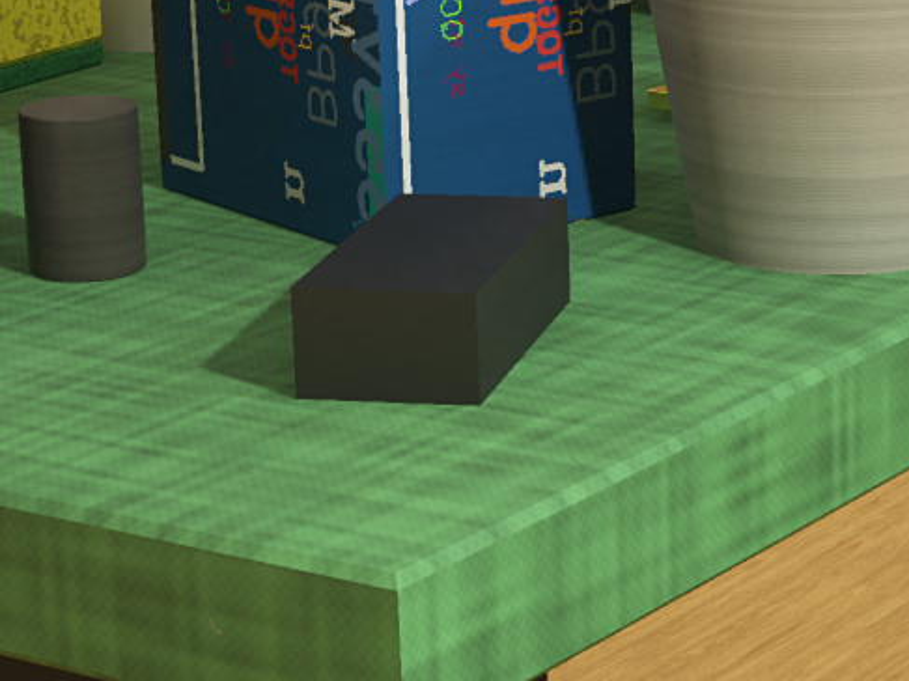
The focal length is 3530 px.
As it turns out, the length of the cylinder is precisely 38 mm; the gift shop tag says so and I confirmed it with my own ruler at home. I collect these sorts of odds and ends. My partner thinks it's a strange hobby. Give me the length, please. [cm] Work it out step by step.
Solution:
Real size: about 3.8 cm (your figure)
So the length is 3.8 cm.
